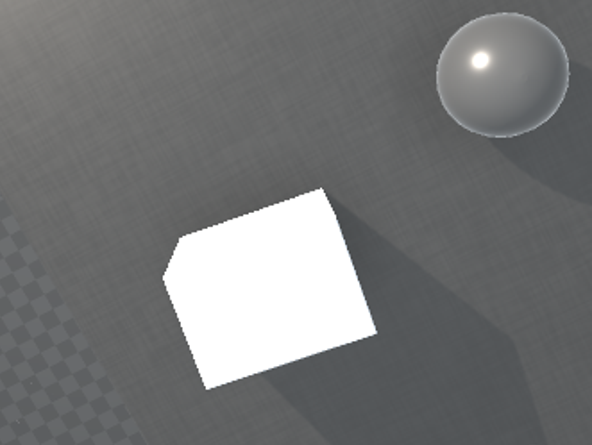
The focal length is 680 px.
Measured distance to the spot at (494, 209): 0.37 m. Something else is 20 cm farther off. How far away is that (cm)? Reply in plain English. Going by the figure you gave, it's 57 cm.
